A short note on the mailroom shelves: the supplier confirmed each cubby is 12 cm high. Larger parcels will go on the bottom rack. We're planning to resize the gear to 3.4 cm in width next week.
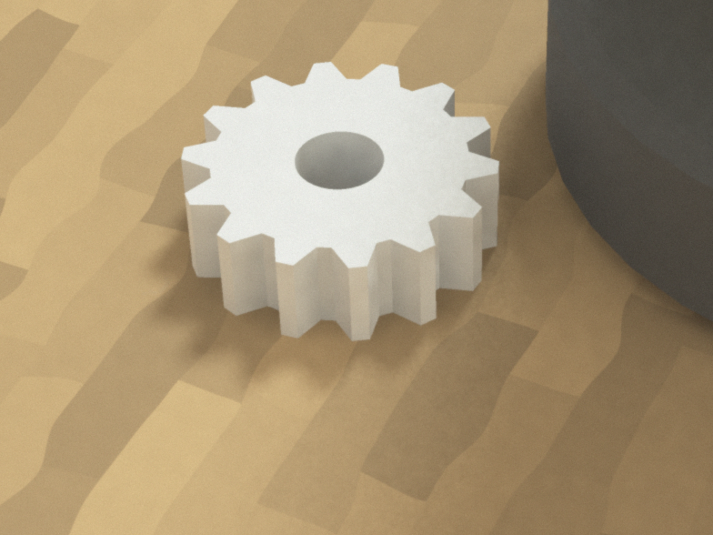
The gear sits 38.5 cm from the camera.
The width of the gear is 5.2 cm.
